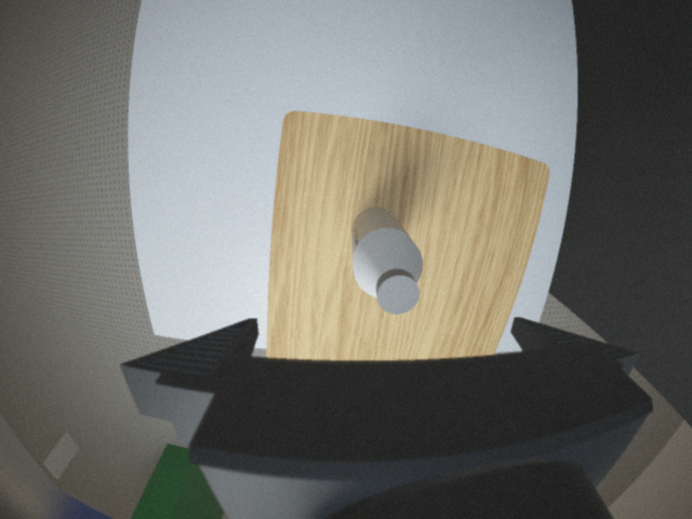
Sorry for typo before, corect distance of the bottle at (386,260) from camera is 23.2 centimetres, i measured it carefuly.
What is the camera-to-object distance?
No need to estimate: it's 23.2 centimetres.

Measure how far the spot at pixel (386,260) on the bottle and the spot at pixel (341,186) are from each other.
I get 16.1 centimetres.

